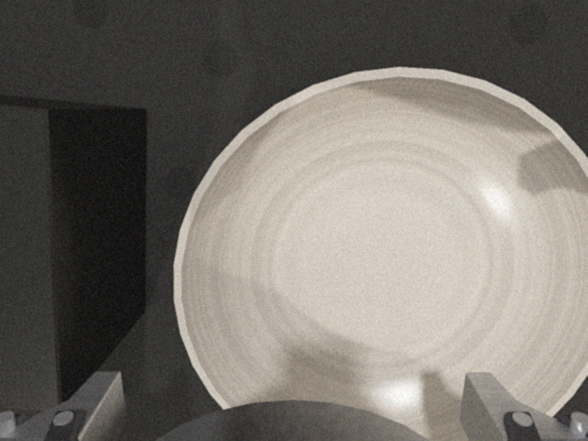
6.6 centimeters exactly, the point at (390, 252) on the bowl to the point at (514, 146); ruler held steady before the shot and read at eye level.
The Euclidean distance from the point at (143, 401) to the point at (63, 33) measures 17.8 centimeters.
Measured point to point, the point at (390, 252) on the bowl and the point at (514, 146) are 6.6 centimeters apart.
